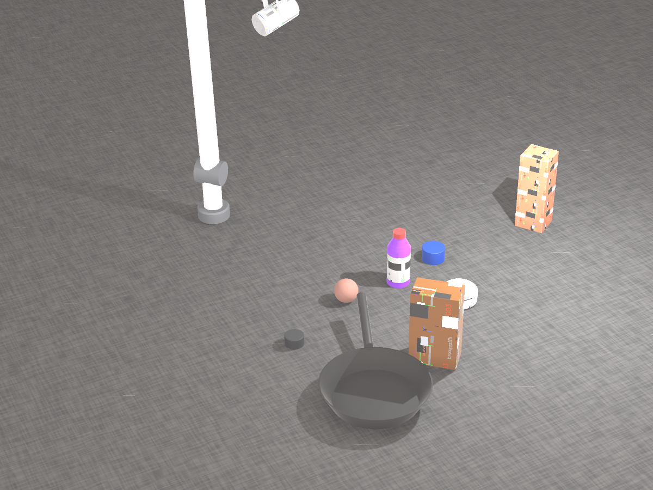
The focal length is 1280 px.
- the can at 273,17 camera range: 3.46 m.
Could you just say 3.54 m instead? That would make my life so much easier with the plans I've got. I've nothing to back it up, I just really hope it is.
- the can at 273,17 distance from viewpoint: 3.46 m.
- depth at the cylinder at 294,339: 2.84 m.
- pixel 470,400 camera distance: 2.7 m.
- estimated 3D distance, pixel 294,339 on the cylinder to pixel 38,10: 2.15 m.
